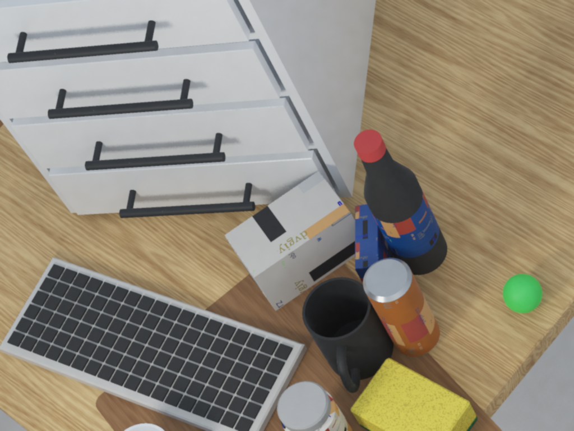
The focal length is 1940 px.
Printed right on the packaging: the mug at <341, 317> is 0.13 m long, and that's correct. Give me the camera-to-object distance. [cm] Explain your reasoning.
Real span = 13.0 cm (your figure)
Edge pixels: (320, 283), (376, 373)
Span in pixels = sqrt((376 - 320)**2 + (373 - 283)**2) = 106 px
Depth = focal length * real span / span in pixels = 1940 * 13.0 / 106 = 237.9 cm
